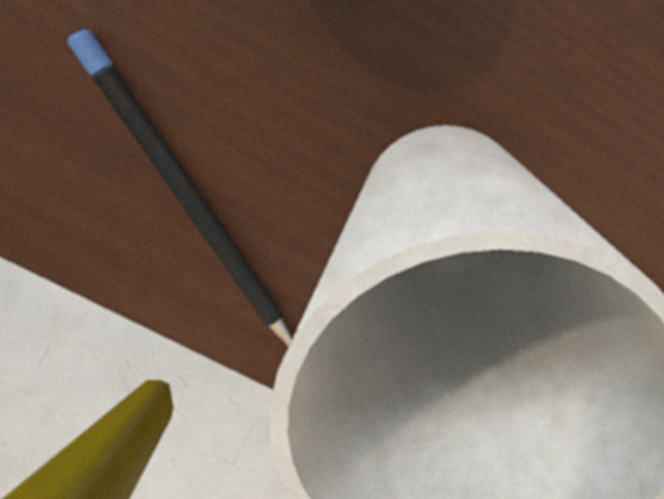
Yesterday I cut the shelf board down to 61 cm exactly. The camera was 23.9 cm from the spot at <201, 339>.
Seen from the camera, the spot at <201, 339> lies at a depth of 23.9 cm.
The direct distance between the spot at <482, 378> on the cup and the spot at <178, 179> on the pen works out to 10.9 cm.
